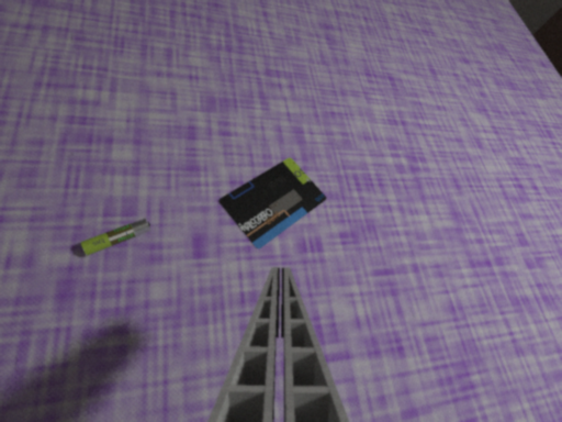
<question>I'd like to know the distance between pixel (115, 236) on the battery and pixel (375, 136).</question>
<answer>approx. 11 inches</answer>
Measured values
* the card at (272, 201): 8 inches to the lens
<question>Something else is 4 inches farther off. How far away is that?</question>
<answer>12 inches</answer>
